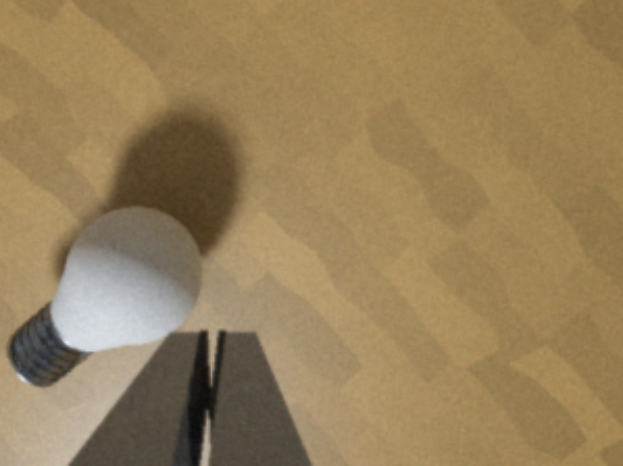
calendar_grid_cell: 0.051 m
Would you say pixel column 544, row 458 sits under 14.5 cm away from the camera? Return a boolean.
False
